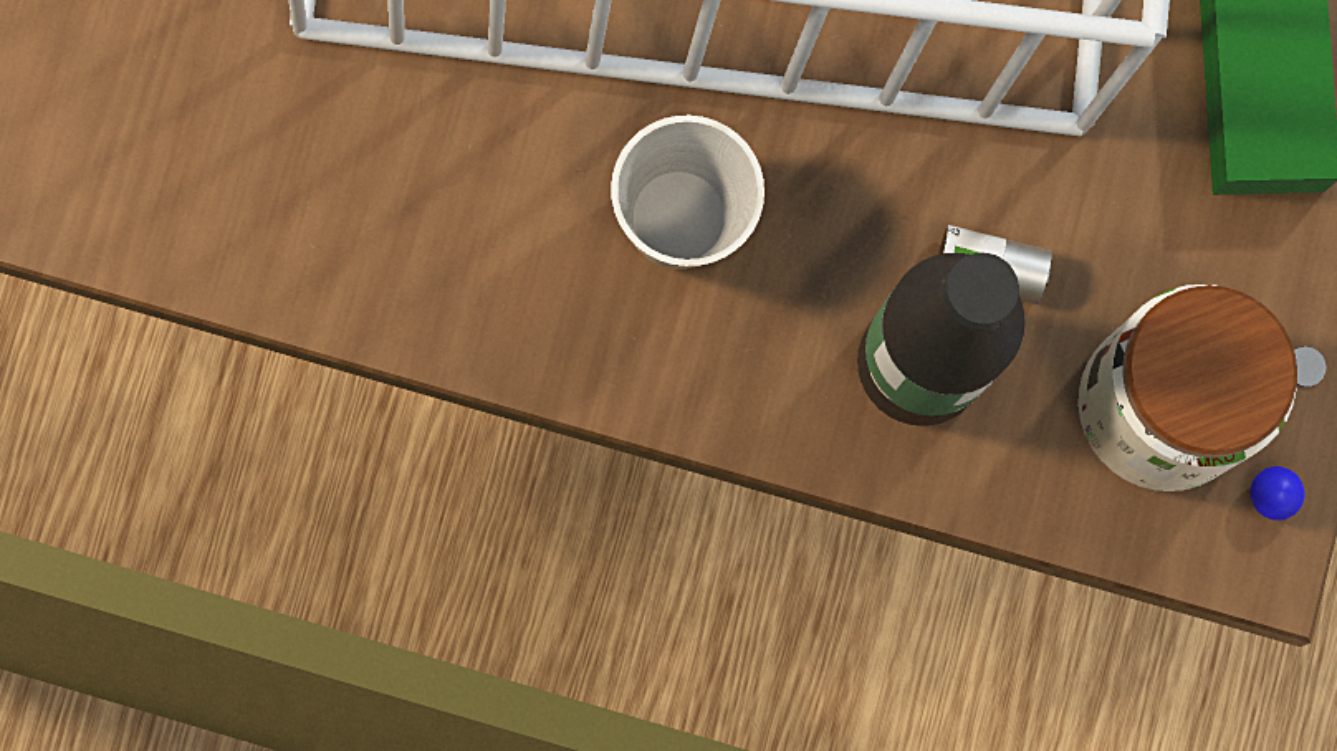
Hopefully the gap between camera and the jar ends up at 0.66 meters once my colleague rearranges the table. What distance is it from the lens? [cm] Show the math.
Actual size: about 7.9 cm
Endpoints: (1137, 311), (1238, 462)
Apparent size = sqrt((1238 - 1137)^2 + (462 - 311)^2) = 182 px
Focal length: about 4240 px
Distance from the camera = focal length * actual size / apparent size = 4240 * 7.9 / 182 = 184.0 cm
